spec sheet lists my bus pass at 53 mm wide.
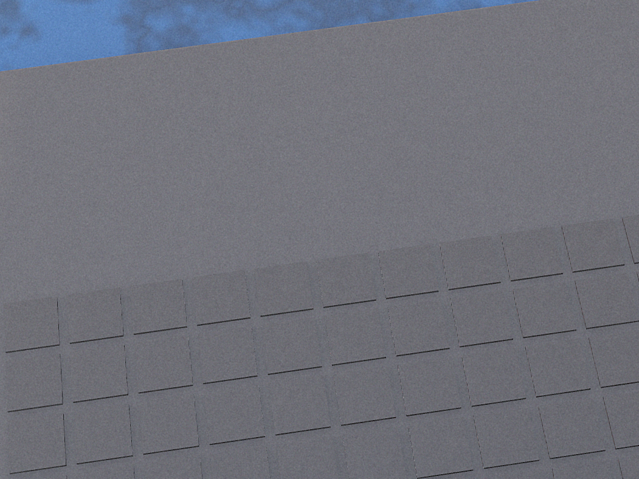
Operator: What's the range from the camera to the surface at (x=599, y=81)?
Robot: 474 mm
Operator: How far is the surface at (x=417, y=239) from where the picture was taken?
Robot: 449 mm
